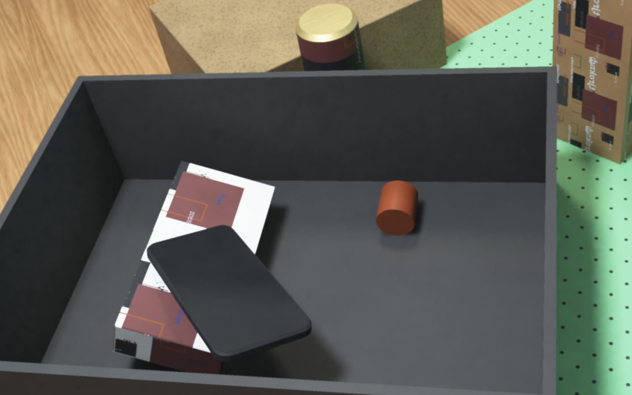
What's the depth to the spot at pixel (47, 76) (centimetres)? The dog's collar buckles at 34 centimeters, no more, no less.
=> roughly 102.4 centimeters
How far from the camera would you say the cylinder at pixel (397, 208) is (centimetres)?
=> roughly 74.4 centimeters
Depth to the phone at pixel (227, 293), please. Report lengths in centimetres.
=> roughly 65.3 centimeters
